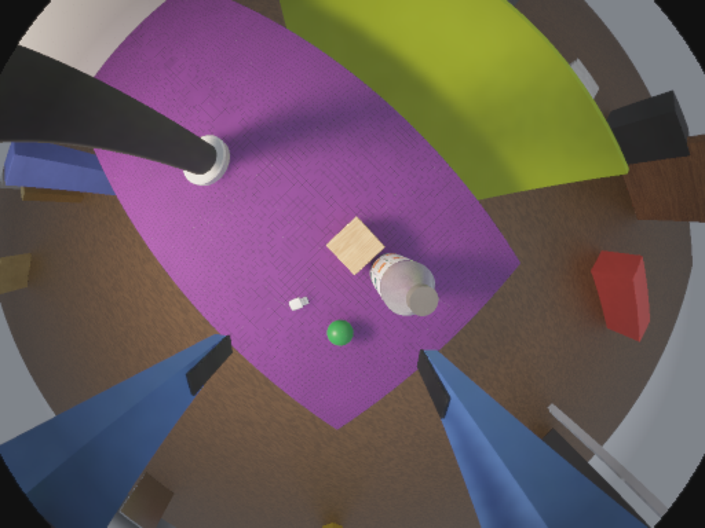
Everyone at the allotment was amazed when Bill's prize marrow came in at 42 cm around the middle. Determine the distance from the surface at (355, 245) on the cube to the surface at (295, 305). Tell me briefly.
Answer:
The distance is about 14.7 cm.
